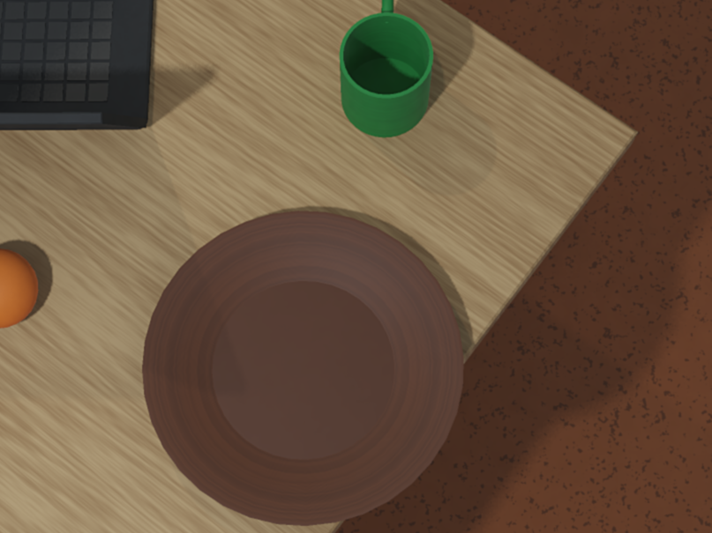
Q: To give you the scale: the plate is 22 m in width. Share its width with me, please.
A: It looks closer to 0.248 m, so I'd double-check that 22 m.
